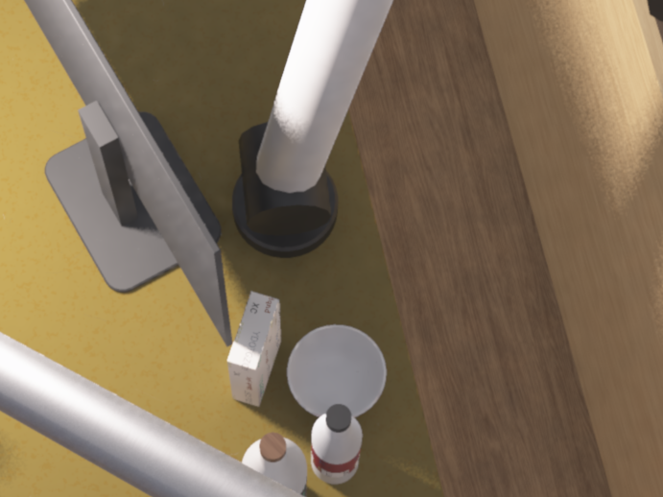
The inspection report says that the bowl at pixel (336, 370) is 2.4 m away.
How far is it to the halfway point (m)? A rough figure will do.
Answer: 1.2
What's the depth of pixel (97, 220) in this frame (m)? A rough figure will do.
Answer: 2.5
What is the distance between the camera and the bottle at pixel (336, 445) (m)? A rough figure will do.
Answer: 2.2
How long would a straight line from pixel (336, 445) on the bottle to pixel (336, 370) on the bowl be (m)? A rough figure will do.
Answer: 0.2
